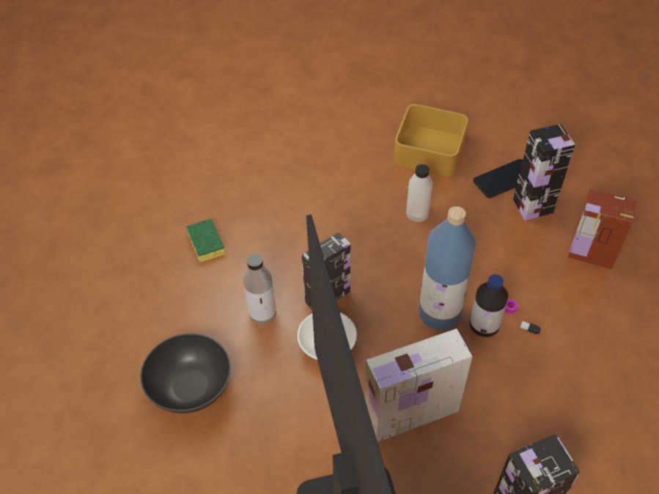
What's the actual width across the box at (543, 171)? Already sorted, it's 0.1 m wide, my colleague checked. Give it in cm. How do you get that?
Physical size = 10.0 cm (given)
So the width is 10.0 cm.
